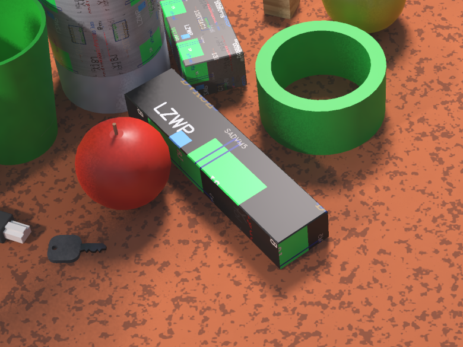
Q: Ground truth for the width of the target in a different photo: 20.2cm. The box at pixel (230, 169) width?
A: 5.1cm or so.
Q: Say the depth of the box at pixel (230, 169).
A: Looks like 84cm.
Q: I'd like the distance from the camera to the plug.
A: It's roughly 82.7cm from the lens.
